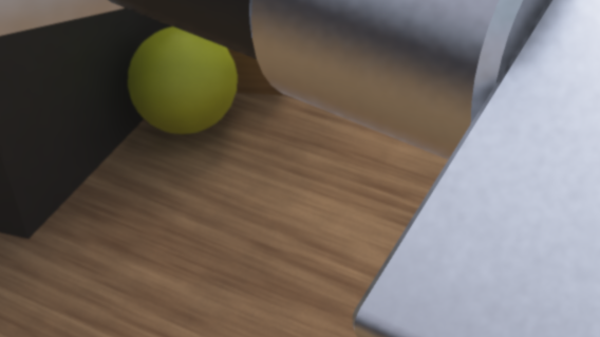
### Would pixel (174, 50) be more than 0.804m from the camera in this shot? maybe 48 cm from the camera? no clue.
No.

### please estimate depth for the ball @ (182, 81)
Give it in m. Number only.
0.575

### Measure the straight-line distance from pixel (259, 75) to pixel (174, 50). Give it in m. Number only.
0.048

